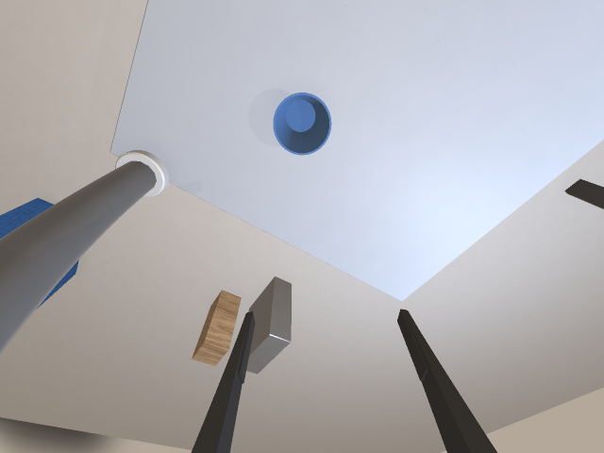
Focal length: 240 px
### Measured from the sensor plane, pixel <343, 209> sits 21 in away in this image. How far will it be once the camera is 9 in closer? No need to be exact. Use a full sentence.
Going by the figure you gave, it's 12 in.

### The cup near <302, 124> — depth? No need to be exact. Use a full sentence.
The distance between the lens and the cup near <302, 124> is 17 in.

